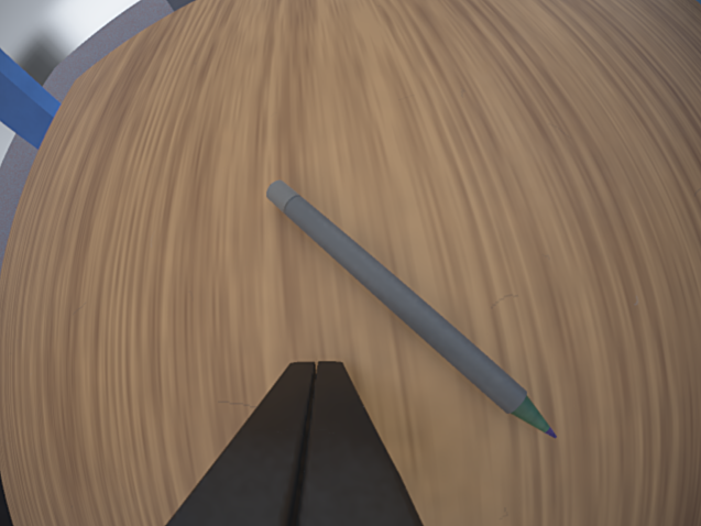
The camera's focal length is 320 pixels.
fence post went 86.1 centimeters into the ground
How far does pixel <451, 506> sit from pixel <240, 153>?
Roughly 16.5 centimeters
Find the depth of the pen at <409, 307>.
Roughly 9.2 centimeters
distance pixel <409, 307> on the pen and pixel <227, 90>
Roughly 15.9 centimeters
